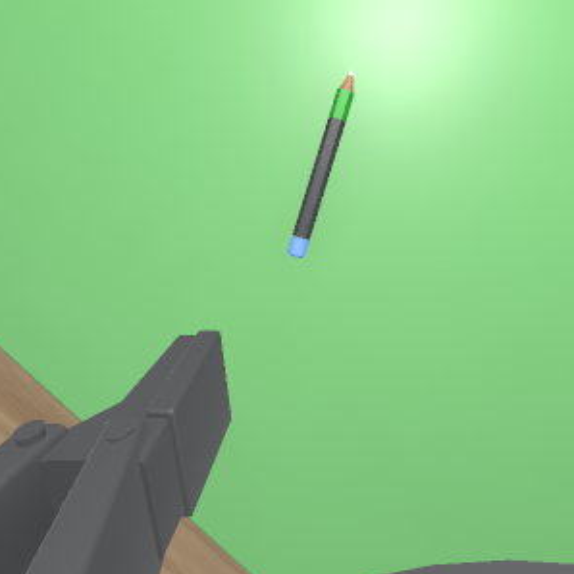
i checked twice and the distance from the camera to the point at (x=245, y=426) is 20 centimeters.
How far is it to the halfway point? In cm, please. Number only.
10

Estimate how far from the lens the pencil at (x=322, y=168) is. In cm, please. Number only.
17.4

